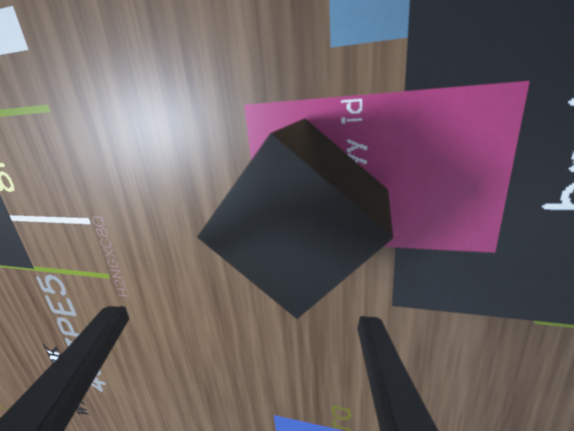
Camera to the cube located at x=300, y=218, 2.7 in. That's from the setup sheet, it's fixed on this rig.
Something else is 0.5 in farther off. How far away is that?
3.2 in
